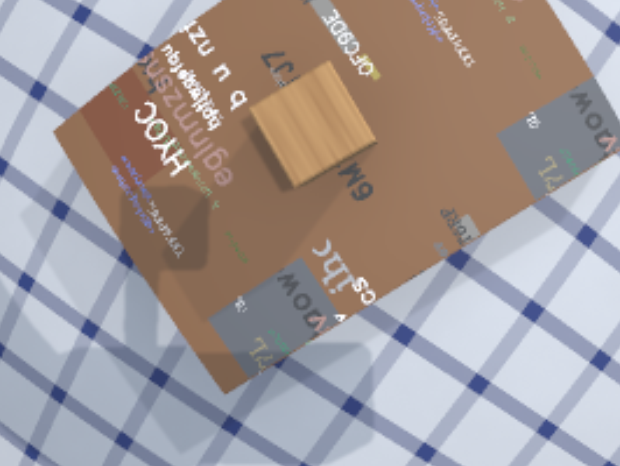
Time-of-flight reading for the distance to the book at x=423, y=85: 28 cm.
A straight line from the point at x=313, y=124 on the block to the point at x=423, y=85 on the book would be 6.2 cm long.
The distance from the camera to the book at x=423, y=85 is 28 cm.
